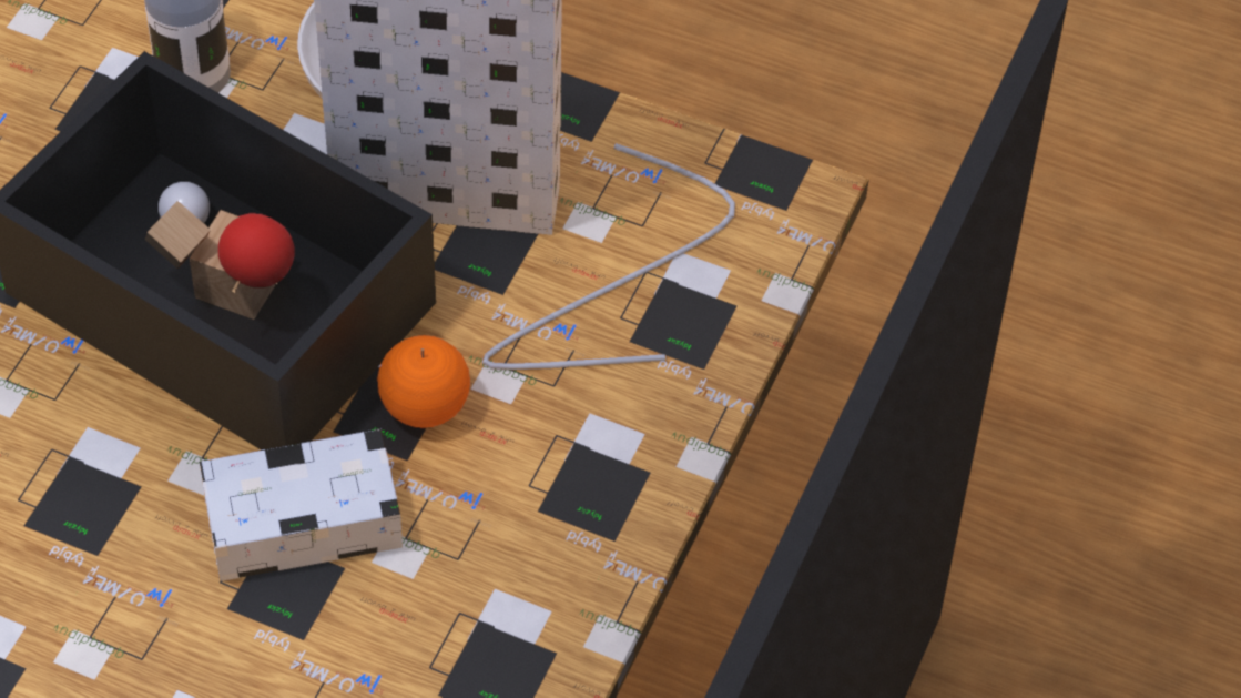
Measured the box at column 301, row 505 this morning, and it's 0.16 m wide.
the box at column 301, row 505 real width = 0.16 m
